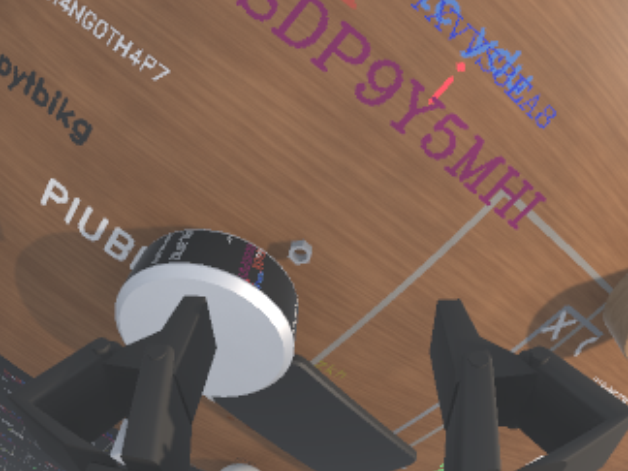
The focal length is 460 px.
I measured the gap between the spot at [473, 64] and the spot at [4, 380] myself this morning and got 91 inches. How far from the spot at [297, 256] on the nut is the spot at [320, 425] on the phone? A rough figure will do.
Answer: 5 inches.
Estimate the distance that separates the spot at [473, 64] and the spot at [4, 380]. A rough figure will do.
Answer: 91 inches.
